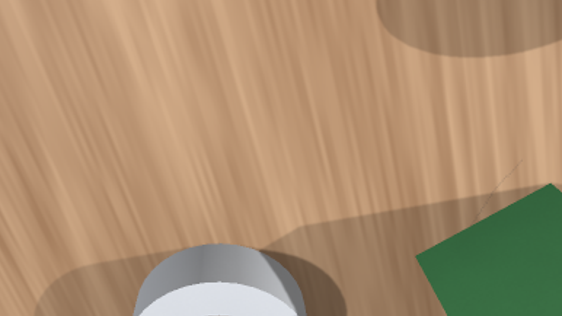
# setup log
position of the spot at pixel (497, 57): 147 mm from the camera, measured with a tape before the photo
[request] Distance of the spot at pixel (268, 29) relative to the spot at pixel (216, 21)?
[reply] 14 mm
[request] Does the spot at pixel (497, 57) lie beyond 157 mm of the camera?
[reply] Nope
